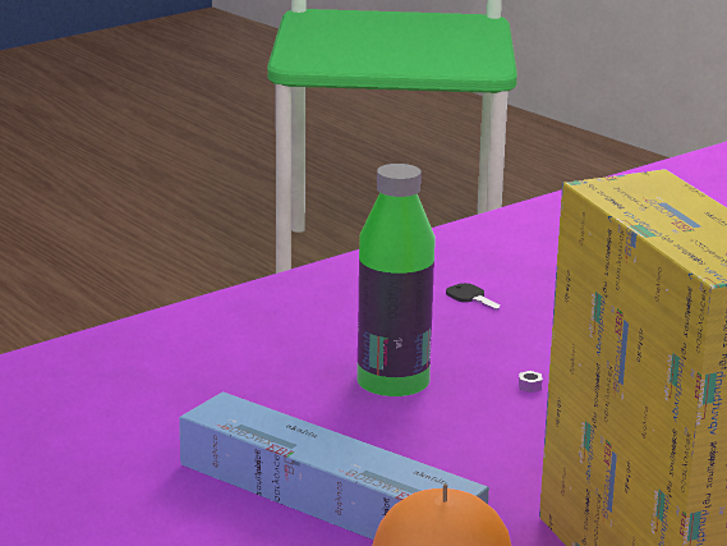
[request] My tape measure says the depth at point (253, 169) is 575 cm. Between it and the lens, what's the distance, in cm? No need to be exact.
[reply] Along the camera's viewing axis, point (253, 169) is 575 cm out.
